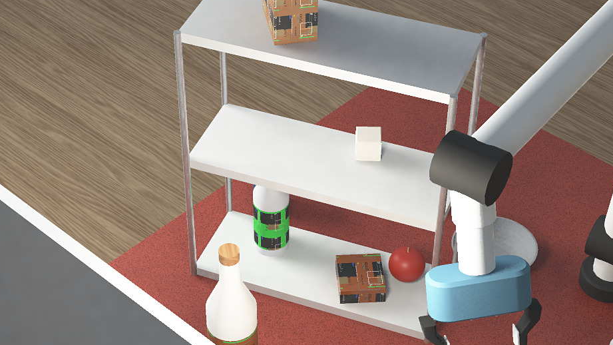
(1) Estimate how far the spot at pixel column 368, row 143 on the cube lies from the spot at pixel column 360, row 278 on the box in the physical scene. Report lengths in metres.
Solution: 0.25 meters
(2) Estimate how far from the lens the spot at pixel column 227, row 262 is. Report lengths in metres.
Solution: 1.83 meters
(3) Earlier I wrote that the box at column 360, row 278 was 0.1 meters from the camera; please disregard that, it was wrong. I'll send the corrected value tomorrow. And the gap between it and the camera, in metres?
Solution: 2.15 meters
